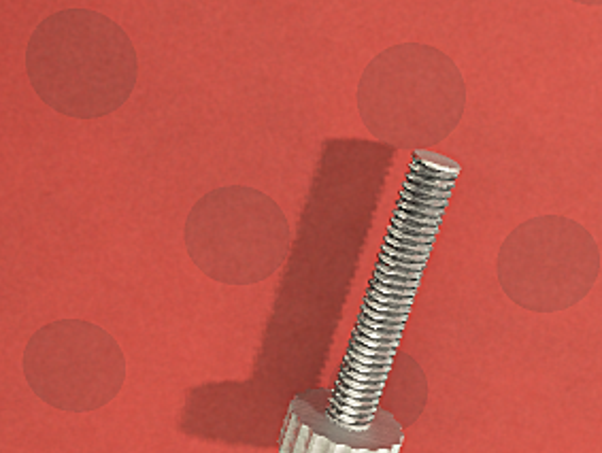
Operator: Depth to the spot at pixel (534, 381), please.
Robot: 24.3 cm.
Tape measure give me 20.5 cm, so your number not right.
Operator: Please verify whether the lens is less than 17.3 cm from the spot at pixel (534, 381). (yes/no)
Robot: No.
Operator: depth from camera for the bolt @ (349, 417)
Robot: 19.4 cm.
